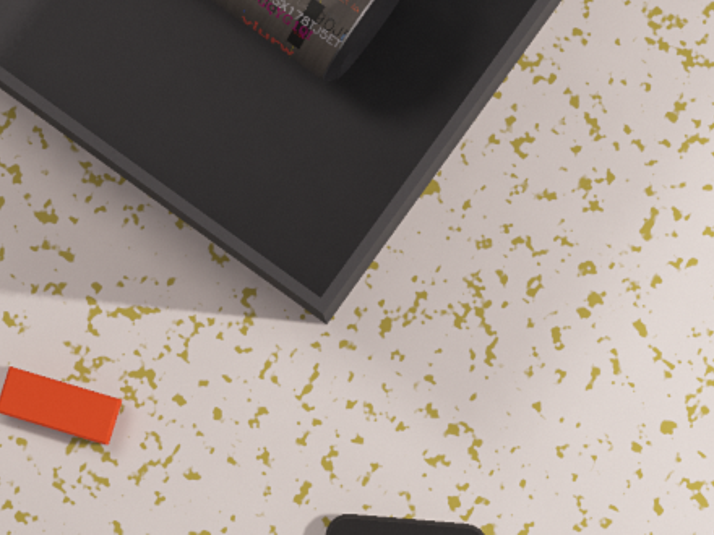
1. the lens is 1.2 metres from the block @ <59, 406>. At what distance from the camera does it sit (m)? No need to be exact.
1.2 metres
